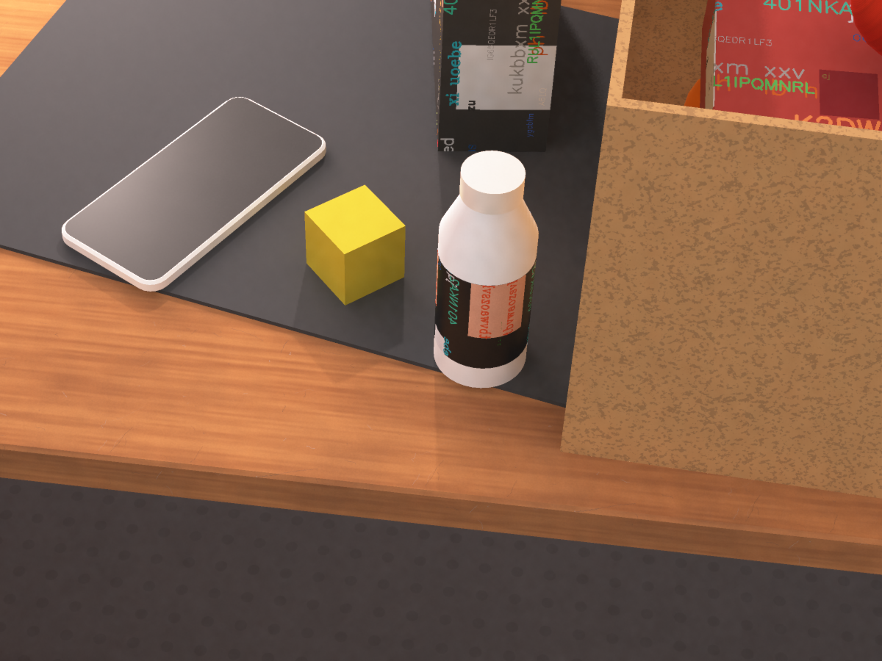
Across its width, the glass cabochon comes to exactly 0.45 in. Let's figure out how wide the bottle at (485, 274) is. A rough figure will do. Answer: ~2 in
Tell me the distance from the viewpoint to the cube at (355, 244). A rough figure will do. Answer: ~34 in
